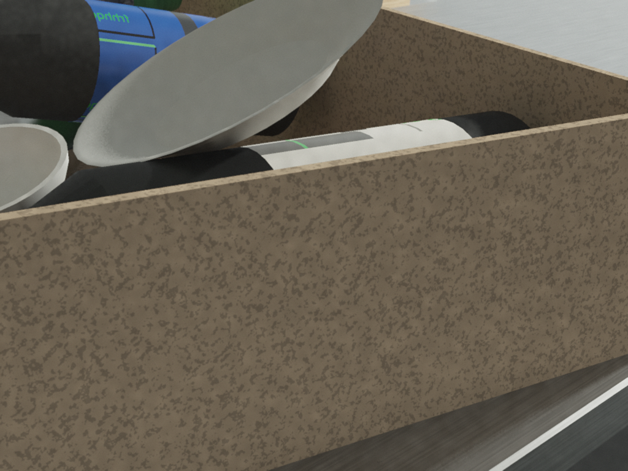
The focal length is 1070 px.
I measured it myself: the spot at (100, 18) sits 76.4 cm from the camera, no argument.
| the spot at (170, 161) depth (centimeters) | 56.3 |
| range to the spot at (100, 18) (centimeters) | 76.4 |
